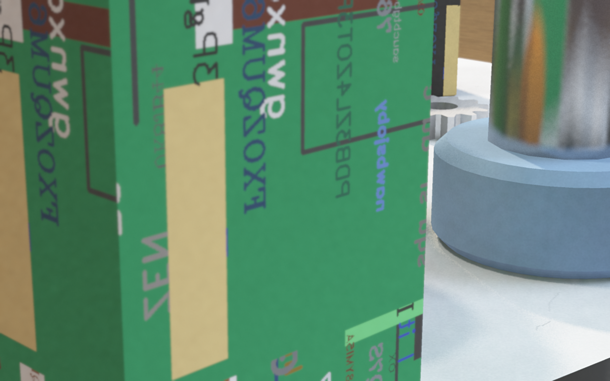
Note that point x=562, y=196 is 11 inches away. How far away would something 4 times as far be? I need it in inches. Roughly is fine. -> 44 inches
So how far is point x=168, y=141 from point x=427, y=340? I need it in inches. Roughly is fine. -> 6 inches
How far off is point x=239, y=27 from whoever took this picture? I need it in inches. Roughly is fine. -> 5 inches
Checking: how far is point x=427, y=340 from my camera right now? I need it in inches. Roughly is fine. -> 10 inches
